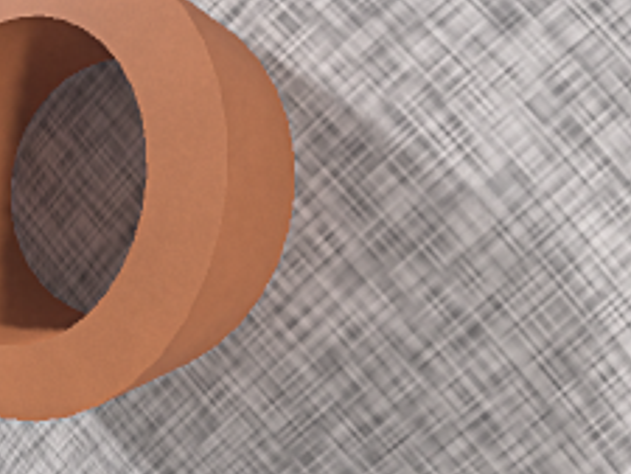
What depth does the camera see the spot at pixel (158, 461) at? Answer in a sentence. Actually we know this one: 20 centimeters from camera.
The scene depth at the spot at pixel (158, 461) is 20 centimeters.
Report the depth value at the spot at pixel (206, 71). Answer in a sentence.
In camera coordinates, the spot at pixel (206, 71) has a depth of 14 centimeters.
